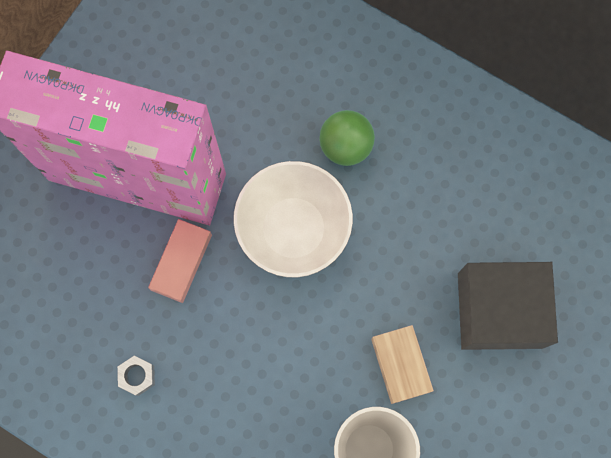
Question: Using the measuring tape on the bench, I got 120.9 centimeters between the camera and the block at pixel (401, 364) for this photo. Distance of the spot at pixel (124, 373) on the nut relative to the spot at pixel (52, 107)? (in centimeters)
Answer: 36.9

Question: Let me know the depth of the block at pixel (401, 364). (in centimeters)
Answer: 120.9

